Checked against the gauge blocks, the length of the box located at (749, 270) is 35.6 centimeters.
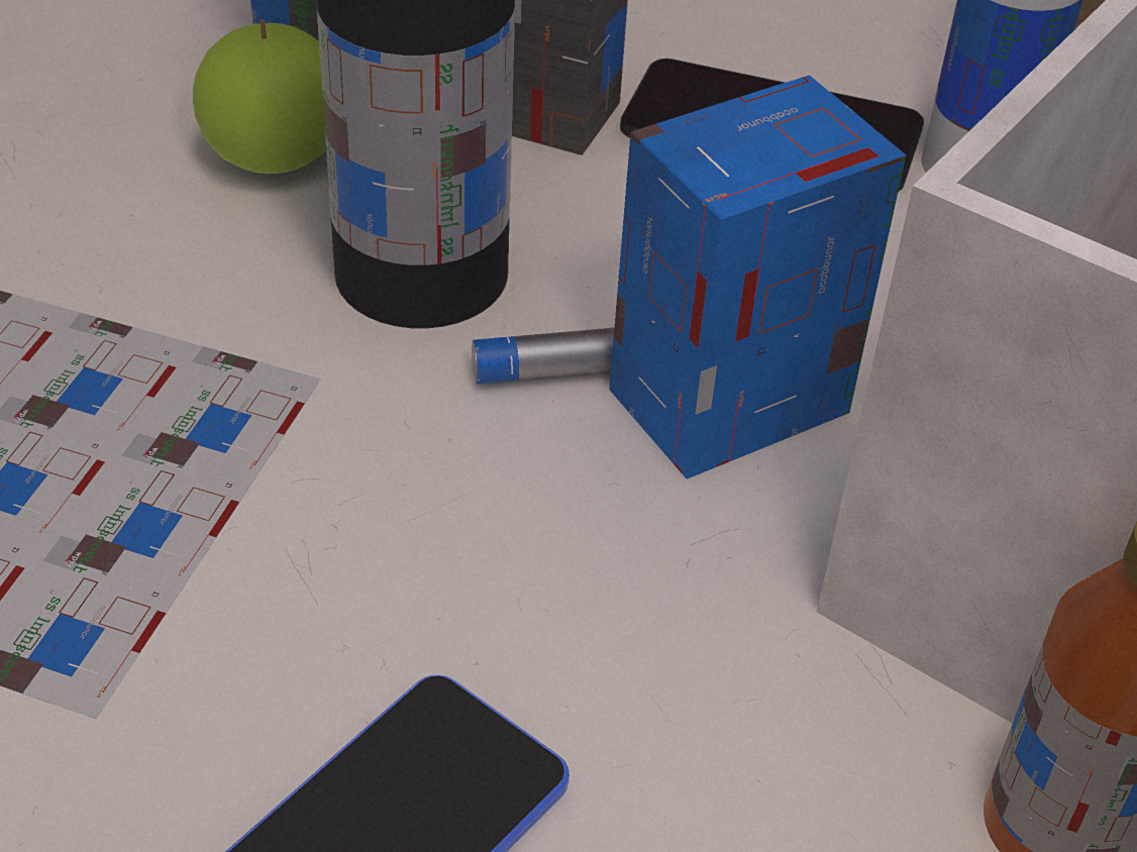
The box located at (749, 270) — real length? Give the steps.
Actual size = 35.6 cm (given)
There's nothing to calculate: the length is 35.6 cm.
